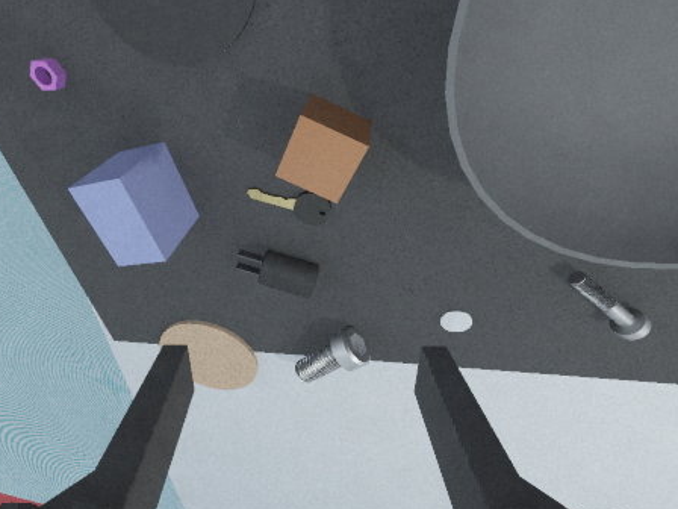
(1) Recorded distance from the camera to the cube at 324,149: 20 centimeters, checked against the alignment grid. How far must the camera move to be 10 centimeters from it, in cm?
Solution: Going by the figure you gave, it's 10 centimeters.
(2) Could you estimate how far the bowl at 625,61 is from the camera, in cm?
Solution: The depth is 19.6 centimeters.
